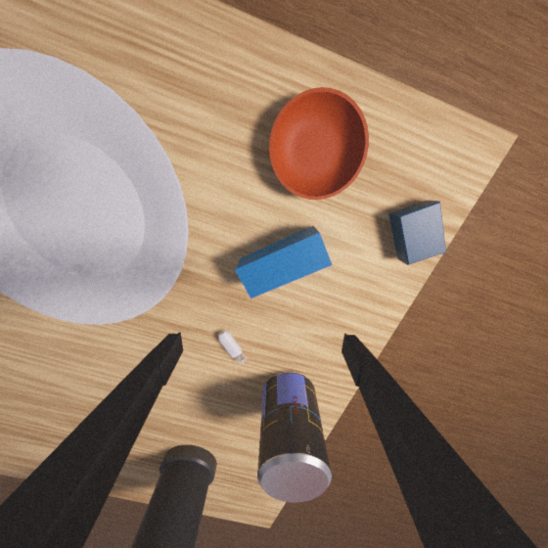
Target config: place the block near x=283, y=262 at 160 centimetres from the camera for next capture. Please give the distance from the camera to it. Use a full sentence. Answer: The block near x=283, y=262 is at a depth of 22 centimetres.
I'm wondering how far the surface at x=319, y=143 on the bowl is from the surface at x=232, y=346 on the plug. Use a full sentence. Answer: Going straight from the surface at x=232, y=346 on the plug to the surface at x=319, y=143 on the bowl covers 24 centimetres.
